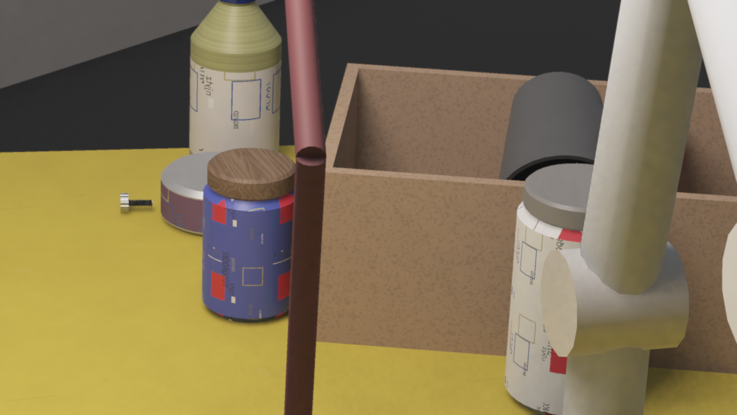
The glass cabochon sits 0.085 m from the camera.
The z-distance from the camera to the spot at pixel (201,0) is 4.8 m.
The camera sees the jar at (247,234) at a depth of 1.5 m.
